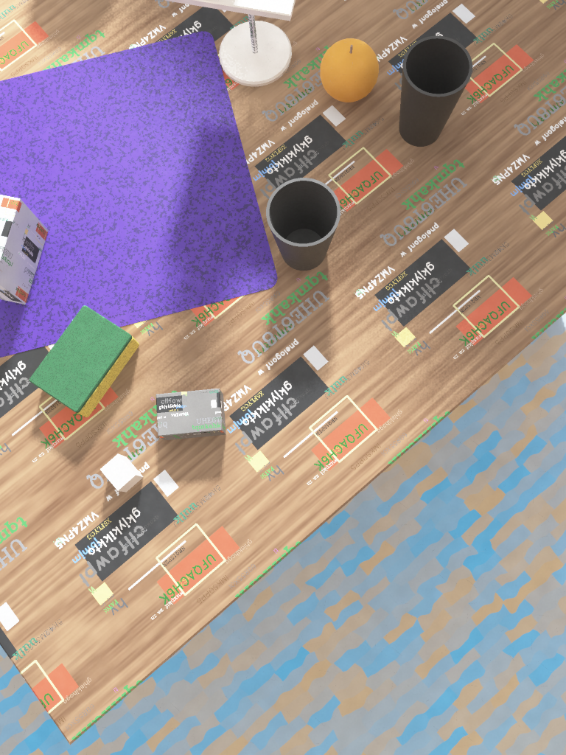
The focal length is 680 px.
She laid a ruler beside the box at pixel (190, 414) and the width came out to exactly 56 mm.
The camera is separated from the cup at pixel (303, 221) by 894 mm.
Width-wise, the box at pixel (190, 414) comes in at 56 mm.
